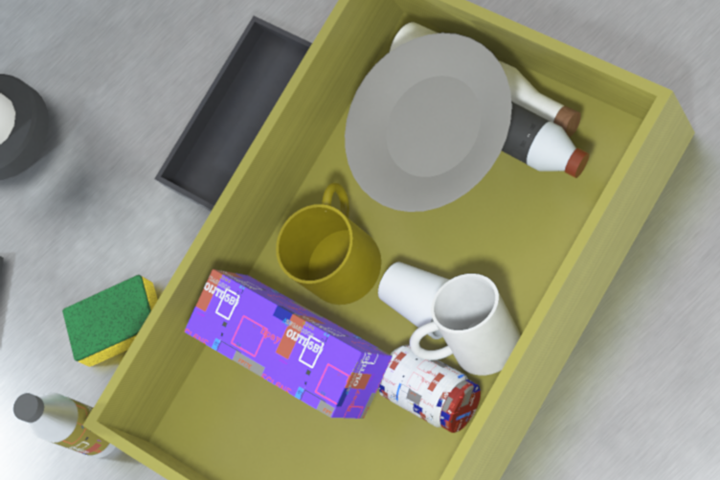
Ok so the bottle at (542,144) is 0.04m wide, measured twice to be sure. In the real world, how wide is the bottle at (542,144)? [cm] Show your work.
Physical size = 4.0 cm (given)
There's nothing to calculate: the width is 4.0 cm.
